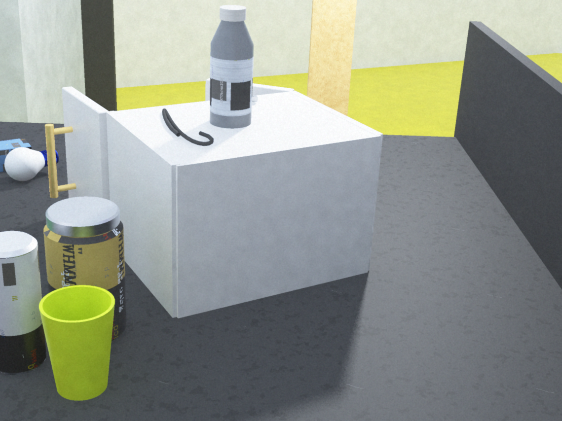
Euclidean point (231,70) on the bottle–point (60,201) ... 24.4 cm.
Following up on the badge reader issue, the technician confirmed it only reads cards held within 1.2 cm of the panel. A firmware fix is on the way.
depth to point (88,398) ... 77 cm.
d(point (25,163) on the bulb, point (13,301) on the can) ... 50.6 cm.
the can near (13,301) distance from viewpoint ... 76.5 cm.
